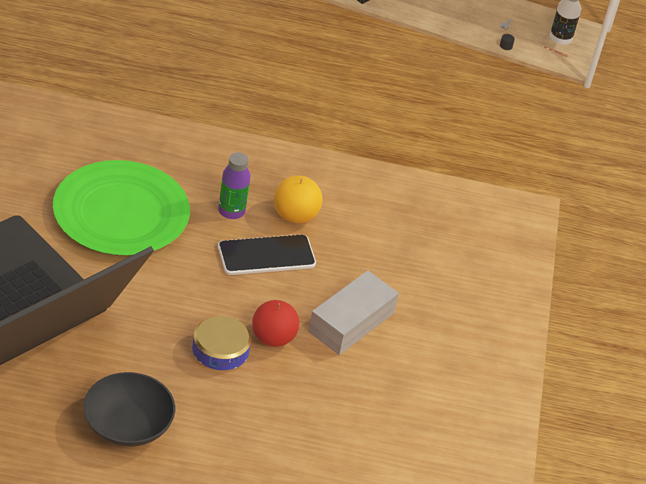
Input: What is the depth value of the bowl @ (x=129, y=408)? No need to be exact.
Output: The bowl @ (x=129, y=408) sits about 258 centimeters away.
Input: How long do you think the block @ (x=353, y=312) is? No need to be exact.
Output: About 14 centimeters.
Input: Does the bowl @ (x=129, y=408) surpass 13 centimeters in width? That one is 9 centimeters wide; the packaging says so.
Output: No
